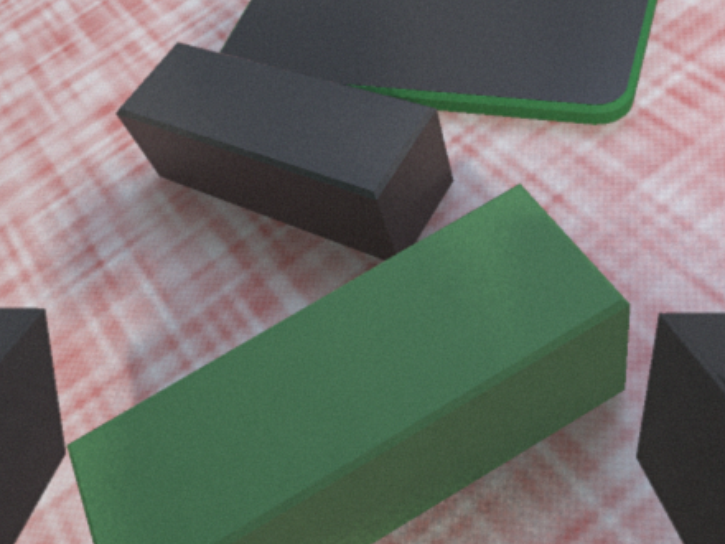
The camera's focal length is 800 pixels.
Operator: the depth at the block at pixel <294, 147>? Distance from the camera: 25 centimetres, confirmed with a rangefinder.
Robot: 25 centimetres.
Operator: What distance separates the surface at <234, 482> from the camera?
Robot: Approximately 18.2 centimetres.
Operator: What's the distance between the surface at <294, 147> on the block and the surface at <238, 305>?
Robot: Approximately 5.9 centimetres.
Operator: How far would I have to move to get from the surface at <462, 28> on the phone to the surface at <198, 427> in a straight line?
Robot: Approximately 19 centimetres.
